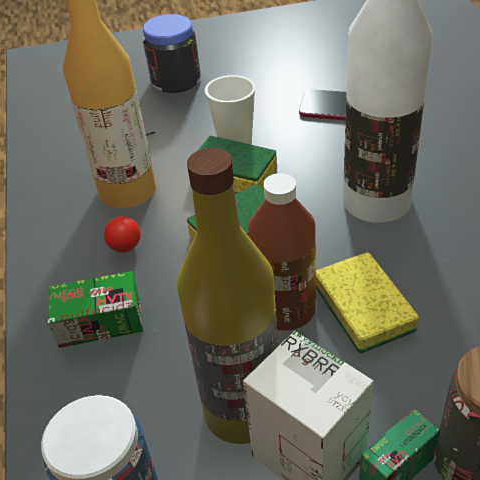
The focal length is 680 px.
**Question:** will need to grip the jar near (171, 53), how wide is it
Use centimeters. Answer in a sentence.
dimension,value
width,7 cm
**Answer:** I'll go with the given 7 cm.

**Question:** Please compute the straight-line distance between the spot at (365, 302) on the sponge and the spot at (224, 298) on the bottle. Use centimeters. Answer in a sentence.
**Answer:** It comes to 23 cm.

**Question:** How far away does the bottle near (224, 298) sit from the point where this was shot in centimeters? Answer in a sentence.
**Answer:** It's 45 cm away.

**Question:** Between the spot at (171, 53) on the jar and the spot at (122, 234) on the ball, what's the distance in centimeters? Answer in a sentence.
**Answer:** I get 32 cm.

